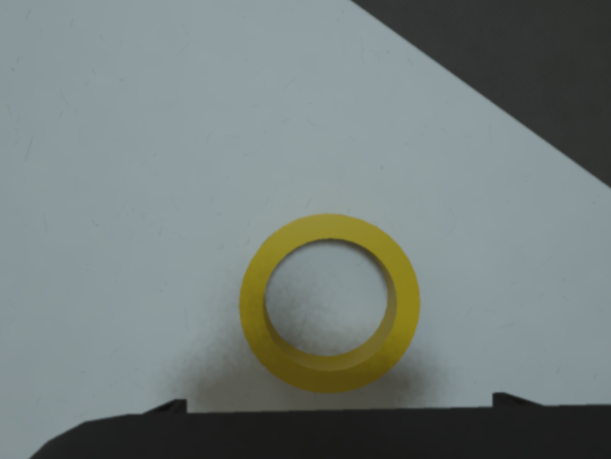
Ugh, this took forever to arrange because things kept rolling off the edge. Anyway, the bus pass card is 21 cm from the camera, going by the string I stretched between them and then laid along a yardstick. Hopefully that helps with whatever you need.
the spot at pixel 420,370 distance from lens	26.8 cm
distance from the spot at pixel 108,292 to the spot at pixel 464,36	98.2 cm
